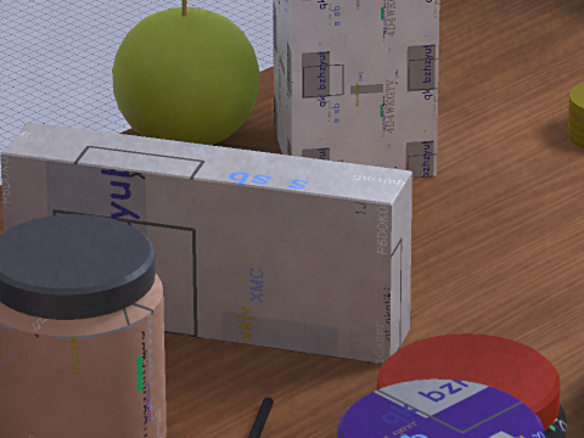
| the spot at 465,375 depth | 4.7 ft |
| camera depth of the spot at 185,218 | 5.4 ft |
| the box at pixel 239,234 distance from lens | 5.4 ft |
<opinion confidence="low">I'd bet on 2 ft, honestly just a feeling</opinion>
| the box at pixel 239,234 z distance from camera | 5.4 ft |
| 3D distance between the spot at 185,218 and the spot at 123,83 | 0.6 ft |
